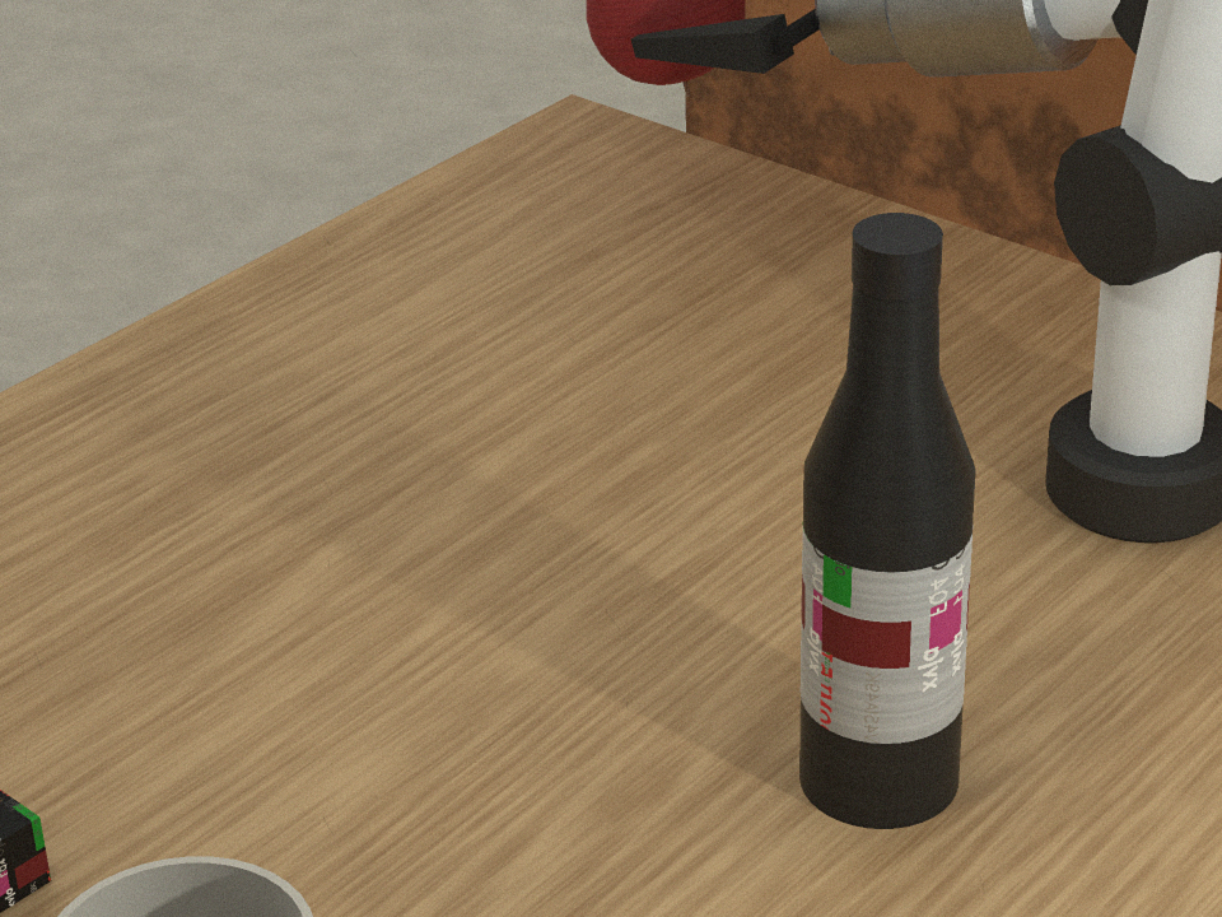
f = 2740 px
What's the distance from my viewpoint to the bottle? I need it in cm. Around 94.1cm.
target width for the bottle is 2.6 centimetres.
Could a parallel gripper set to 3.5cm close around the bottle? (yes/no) No.
